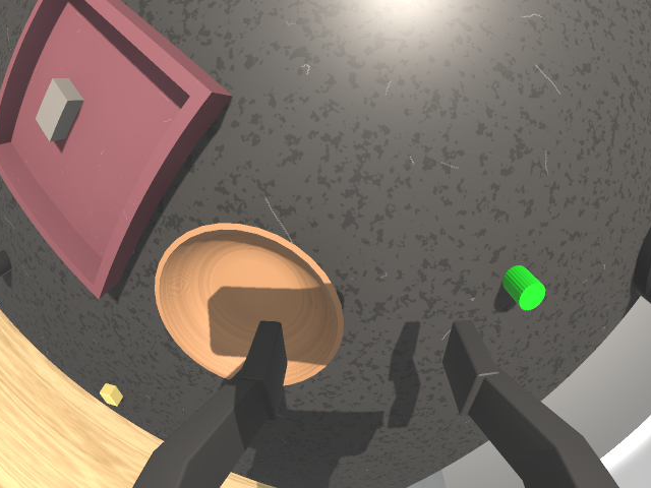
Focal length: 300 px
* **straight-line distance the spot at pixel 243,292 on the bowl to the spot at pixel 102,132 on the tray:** 134 millimeters
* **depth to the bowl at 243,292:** 173 millimeters
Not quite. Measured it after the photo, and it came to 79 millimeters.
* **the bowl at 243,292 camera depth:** 79 millimeters
